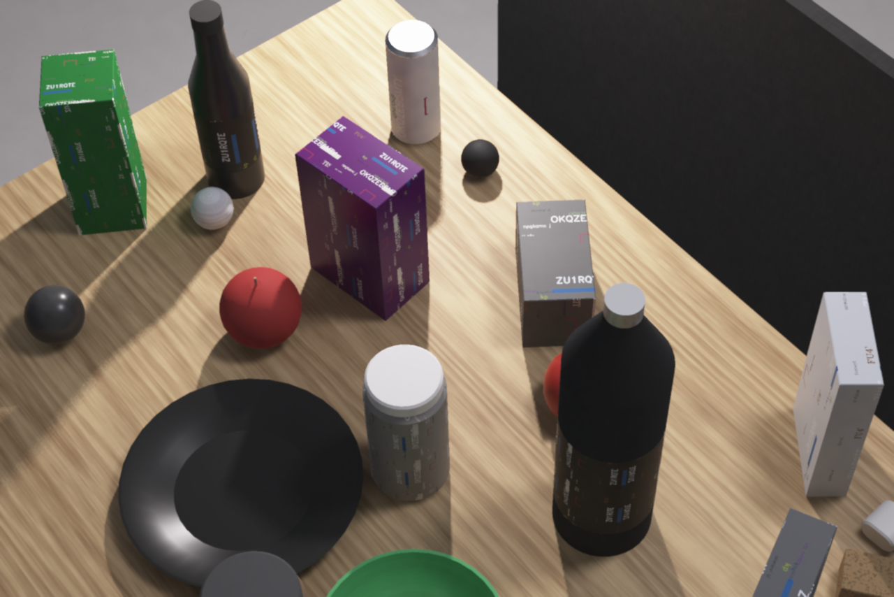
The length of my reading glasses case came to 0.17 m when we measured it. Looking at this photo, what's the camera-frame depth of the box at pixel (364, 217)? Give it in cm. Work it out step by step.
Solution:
True size: about 19.4 cm
Edges: (353, 122), (381, 317)
Apparent size = sqrt((381 - 353)^2 + (317 - 122)^2) = 197 px
Focal length: about 1620 px
Depth = focal length * true size / apparent size = 1620 * 19.4 / 197 = 159.5 cm
